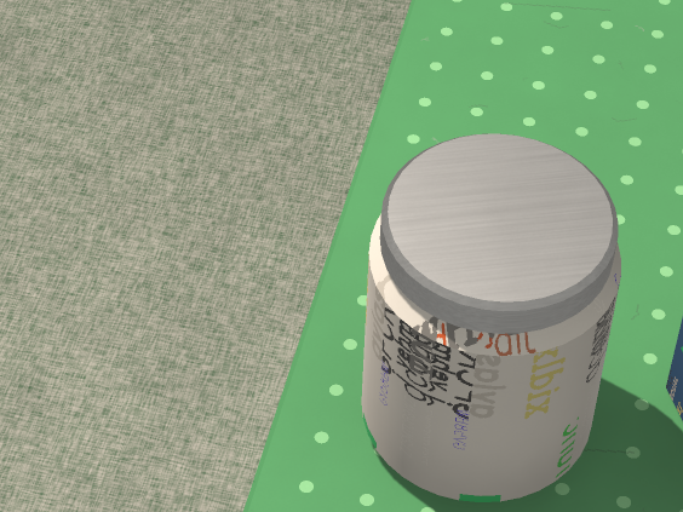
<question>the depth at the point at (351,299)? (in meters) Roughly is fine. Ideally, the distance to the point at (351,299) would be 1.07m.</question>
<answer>~0.75m</answer>
